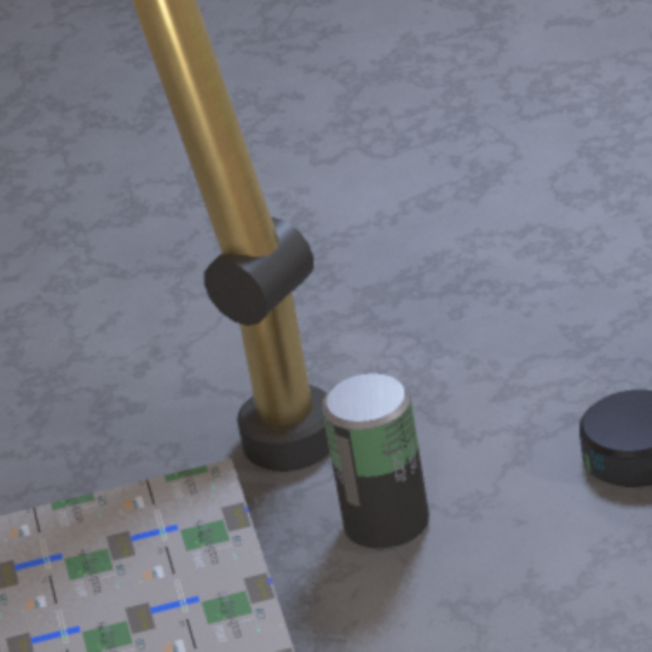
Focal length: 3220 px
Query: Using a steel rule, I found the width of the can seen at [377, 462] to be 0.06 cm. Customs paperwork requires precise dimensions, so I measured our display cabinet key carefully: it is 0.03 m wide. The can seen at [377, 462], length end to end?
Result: 0.13 m
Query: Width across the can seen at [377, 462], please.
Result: It looks closer to 0.06 m, so I'd double-check that 0.06 cm.
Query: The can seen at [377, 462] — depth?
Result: 2.37 m
